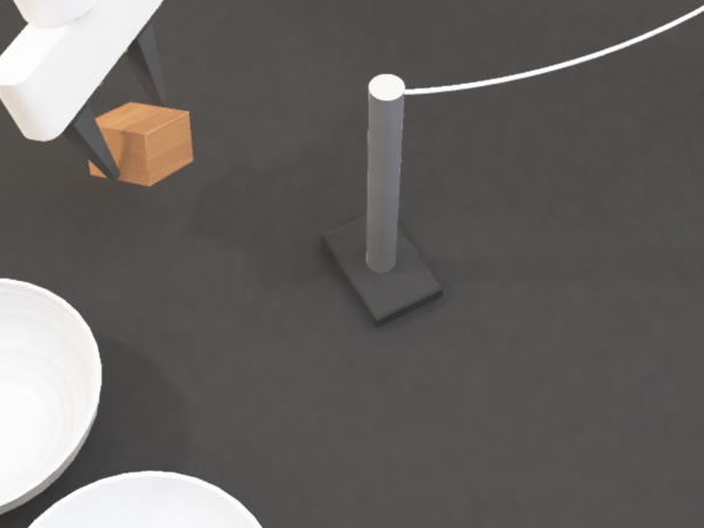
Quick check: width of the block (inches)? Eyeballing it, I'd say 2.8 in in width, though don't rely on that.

~2.5 in

